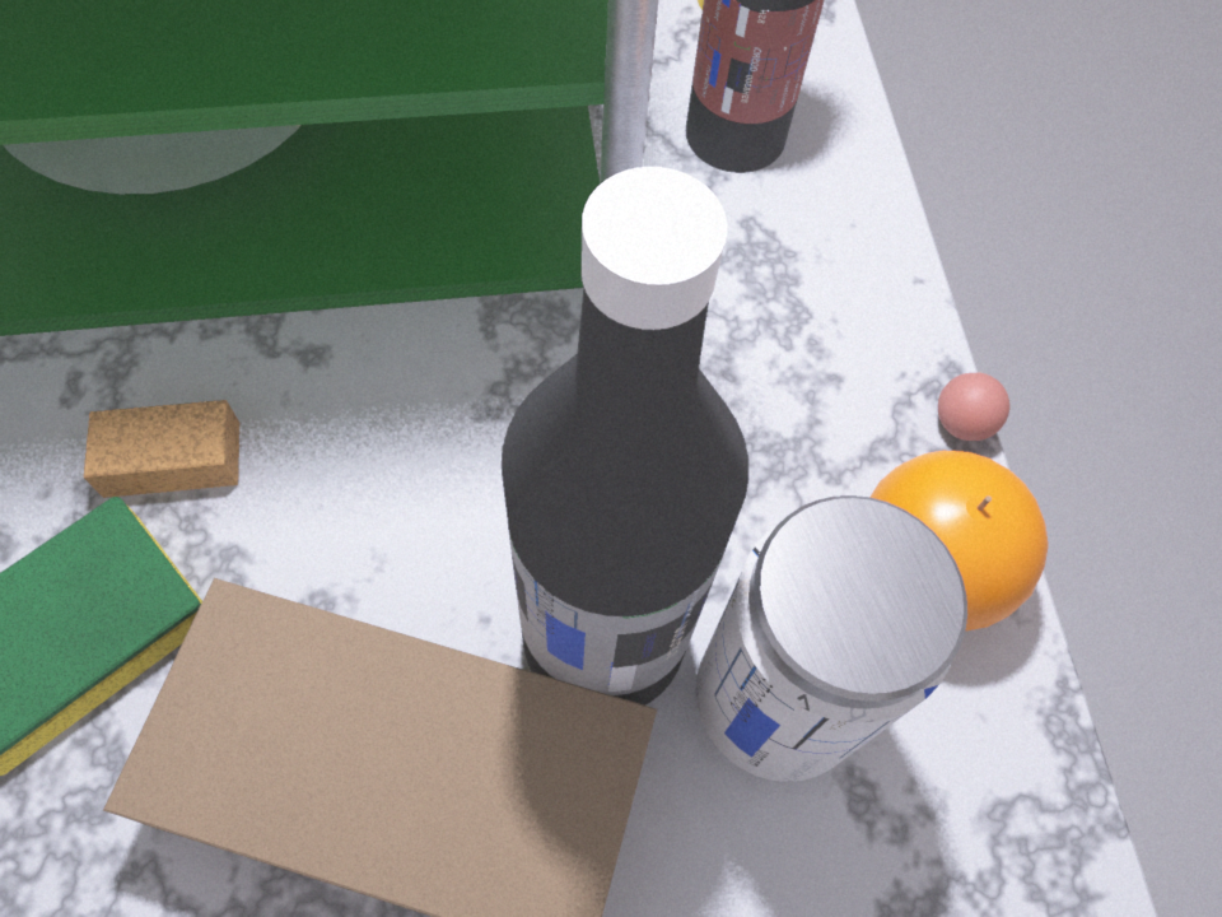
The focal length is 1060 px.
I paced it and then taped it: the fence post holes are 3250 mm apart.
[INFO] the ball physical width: 34 mm
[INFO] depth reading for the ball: 515 mm
